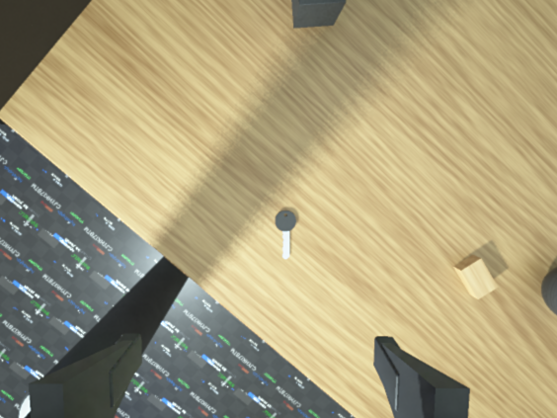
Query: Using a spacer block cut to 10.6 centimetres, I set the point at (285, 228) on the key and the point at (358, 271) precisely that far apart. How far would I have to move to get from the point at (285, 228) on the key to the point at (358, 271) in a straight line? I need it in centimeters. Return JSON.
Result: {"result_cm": 10.6}
